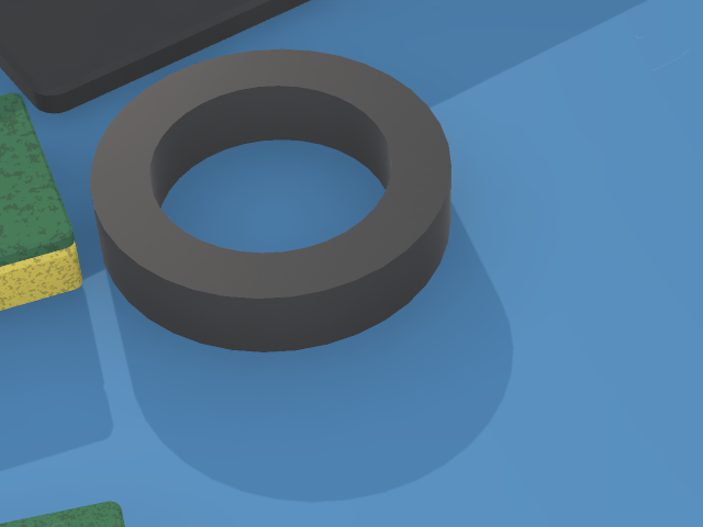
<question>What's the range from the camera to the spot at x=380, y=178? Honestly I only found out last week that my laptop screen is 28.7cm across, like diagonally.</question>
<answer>Seen from the camera, the spot at x=380, y=178 lies at a depth of 61.6cm.</answer>
